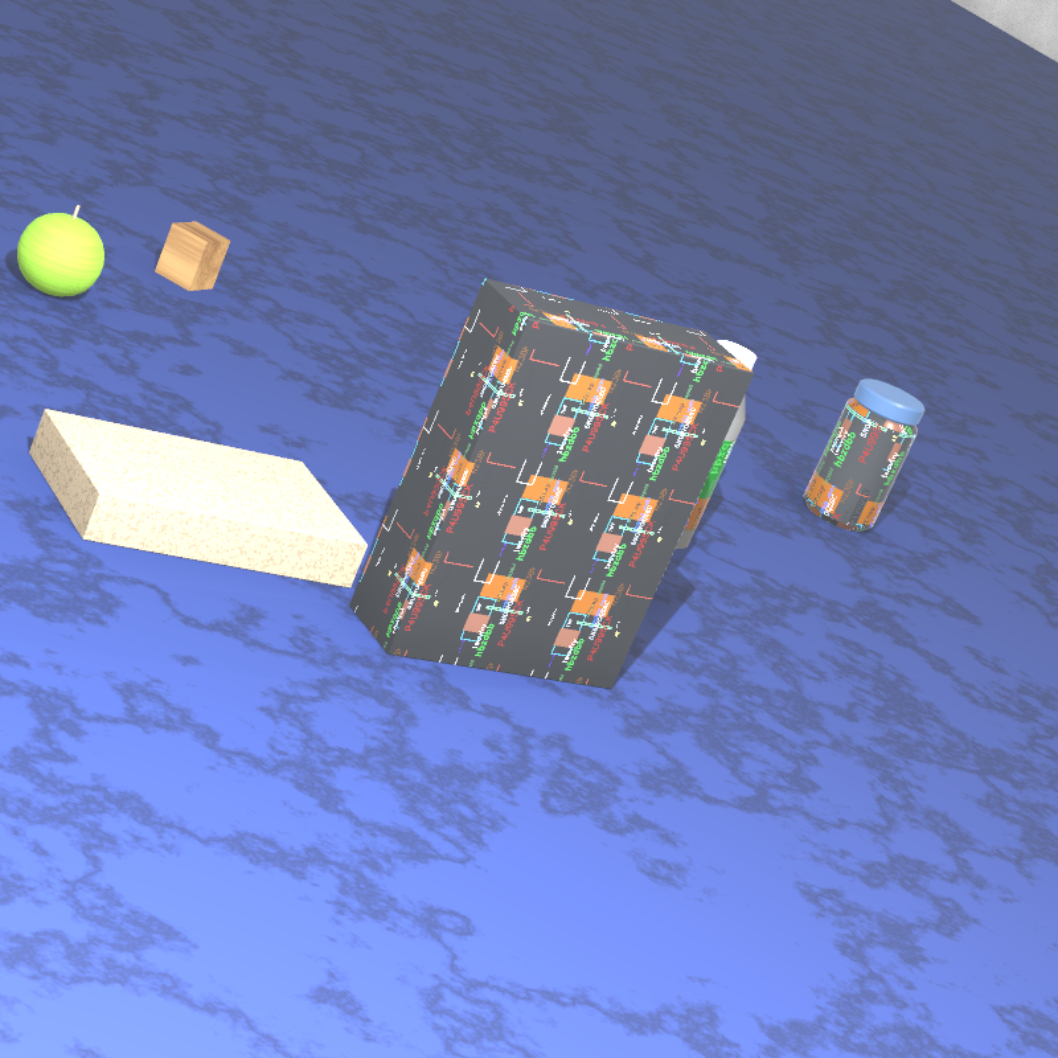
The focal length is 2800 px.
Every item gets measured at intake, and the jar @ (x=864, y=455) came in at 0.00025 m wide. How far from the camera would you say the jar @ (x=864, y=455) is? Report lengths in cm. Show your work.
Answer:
0.00025 m can't be right, so I'll go by the picture.
Physical size ≈ 5.9 cm
Opposite edges: (829, 439), (897, 471)
Apparent size = √((897 - 829)² + (471 - 439)²) = 75 px
Depth = focal length · physical size / apparent size = 2800 · 5.9 / 75 = 220.3 cm
